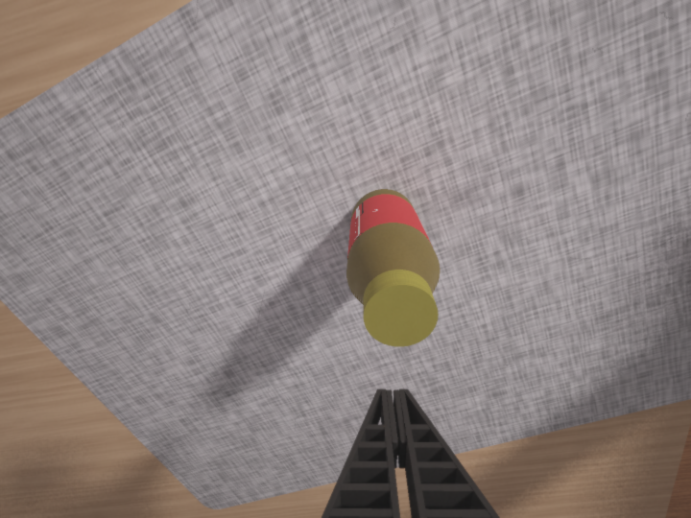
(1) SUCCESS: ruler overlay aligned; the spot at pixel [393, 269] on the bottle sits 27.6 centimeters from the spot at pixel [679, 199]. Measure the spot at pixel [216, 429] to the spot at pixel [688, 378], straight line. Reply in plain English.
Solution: Straight line: 53.3 centimeters.
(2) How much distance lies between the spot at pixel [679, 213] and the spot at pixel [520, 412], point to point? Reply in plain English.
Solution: I get 25.1 centimeters.
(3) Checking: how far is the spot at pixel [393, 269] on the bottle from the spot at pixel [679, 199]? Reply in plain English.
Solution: 27.6 centimeters, going by the figure you gave.
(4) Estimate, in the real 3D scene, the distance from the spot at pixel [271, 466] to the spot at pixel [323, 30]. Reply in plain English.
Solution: I get 49.1 centimeters.
